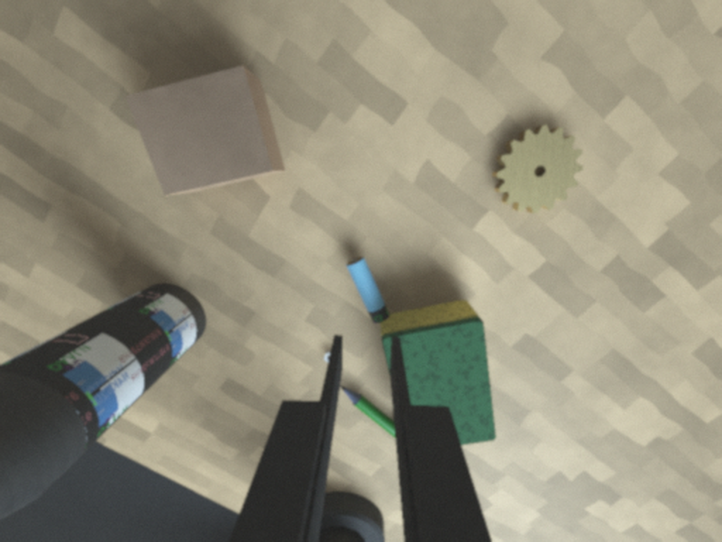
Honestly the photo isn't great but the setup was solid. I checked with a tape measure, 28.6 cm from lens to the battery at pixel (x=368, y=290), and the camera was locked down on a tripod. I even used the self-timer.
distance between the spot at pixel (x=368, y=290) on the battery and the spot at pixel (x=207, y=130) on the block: 18.6 cm.
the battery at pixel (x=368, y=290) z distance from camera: 28.6 cm.
